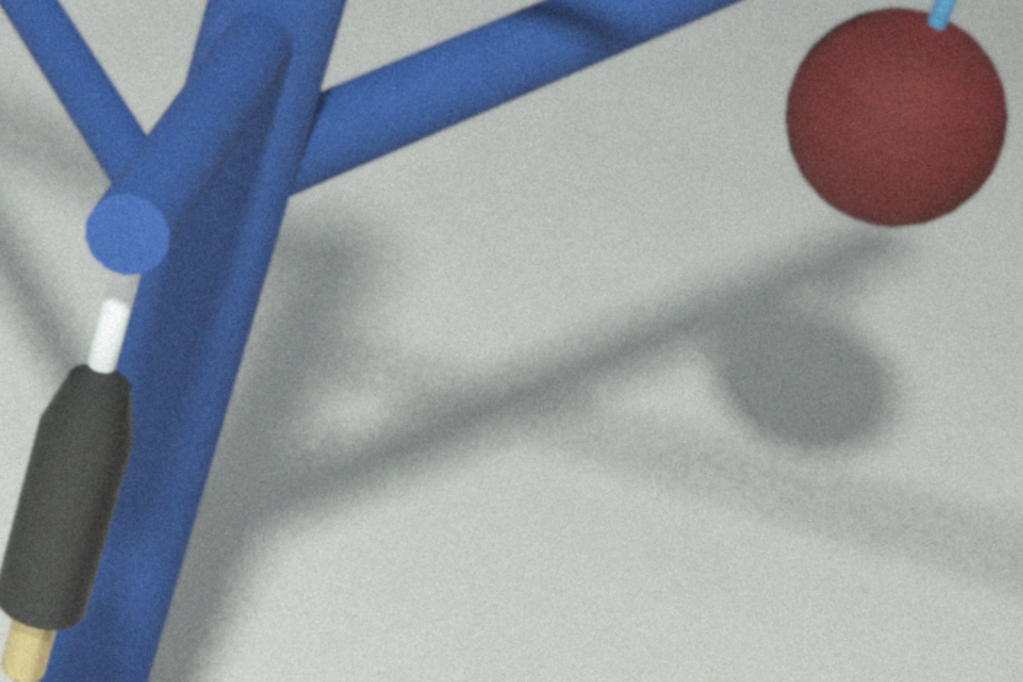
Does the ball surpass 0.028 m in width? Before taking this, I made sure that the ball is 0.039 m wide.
yep
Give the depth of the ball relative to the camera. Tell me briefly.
0.558 m.
